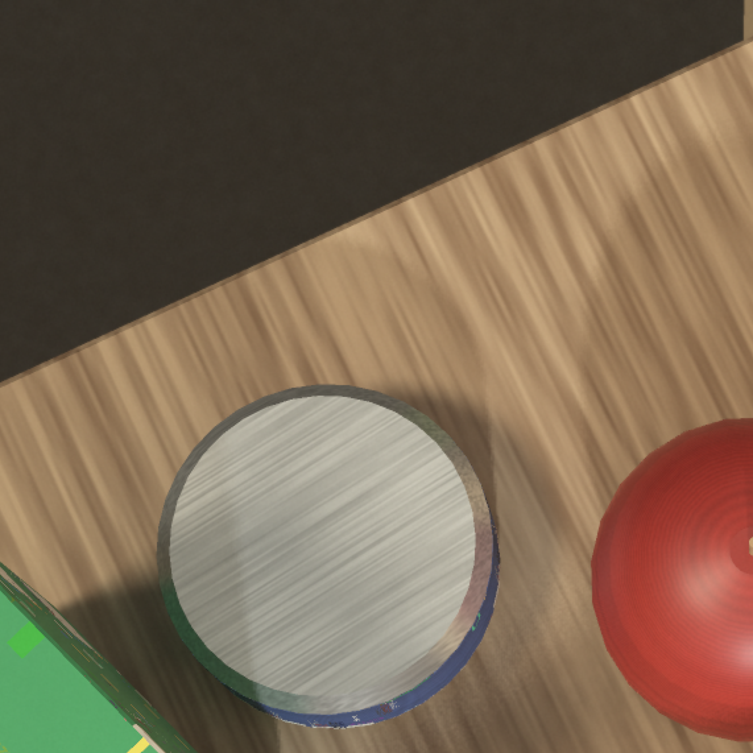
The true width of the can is 0.087 m.
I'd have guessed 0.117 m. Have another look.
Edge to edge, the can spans 0.087 m.
